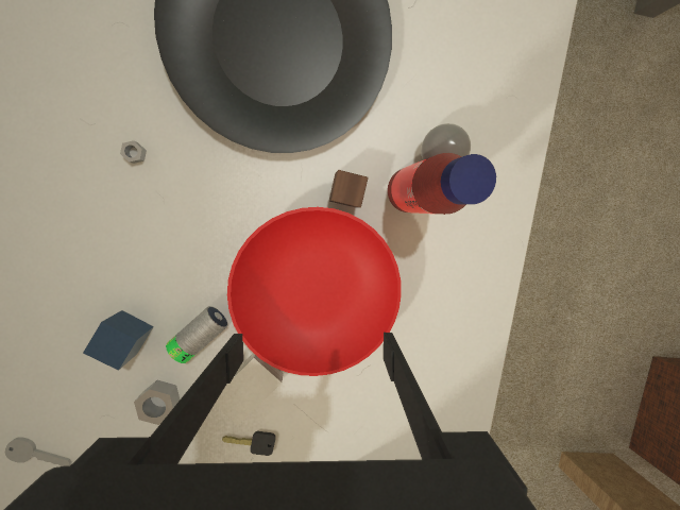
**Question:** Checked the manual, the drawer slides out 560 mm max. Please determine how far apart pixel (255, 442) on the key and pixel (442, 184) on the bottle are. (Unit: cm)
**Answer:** 30.8 cm or so.

